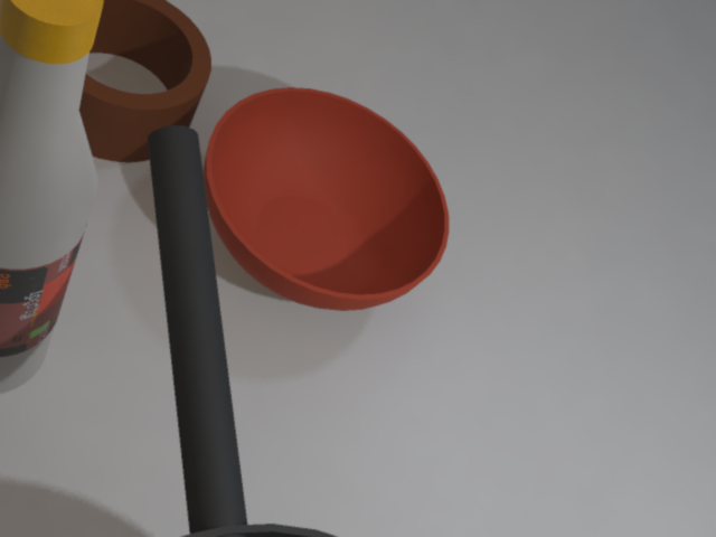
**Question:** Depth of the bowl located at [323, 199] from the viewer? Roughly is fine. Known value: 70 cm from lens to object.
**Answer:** 70 cm

